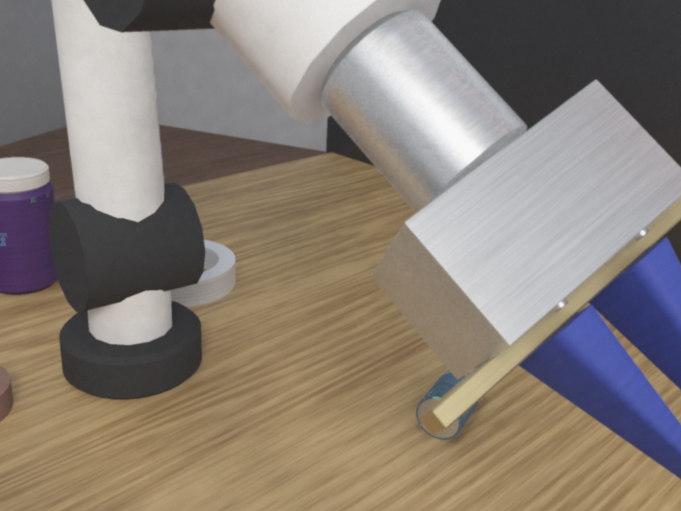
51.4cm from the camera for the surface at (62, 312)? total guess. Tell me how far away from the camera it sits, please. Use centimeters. 68.7
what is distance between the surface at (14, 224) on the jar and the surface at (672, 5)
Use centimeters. 66.3
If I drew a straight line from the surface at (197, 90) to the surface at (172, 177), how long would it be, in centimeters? 90.3
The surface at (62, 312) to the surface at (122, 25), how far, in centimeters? 49.7
